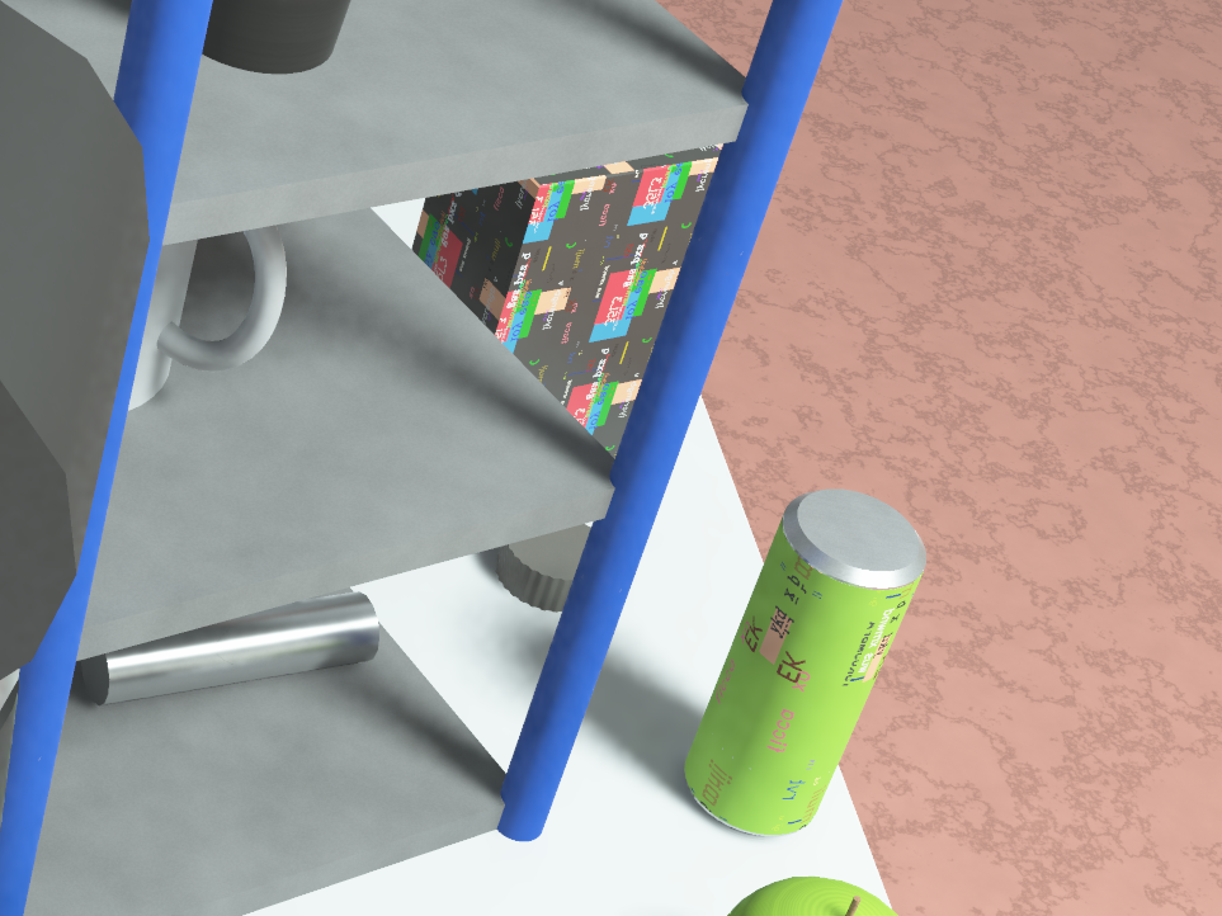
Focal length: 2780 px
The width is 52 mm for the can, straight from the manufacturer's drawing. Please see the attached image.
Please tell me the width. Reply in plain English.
52 mm wide.

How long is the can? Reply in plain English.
139 mm.

